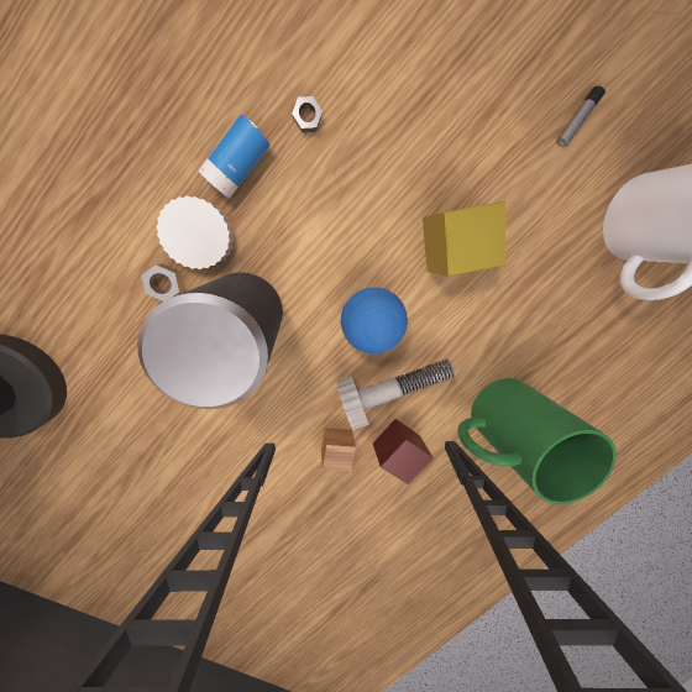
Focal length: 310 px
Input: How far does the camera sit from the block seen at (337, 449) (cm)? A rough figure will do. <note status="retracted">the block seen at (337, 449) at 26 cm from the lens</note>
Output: 30 cm
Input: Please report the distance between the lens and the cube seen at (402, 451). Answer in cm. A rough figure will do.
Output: 30 cm
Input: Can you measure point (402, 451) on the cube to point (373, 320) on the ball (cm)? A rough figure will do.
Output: 14 cm
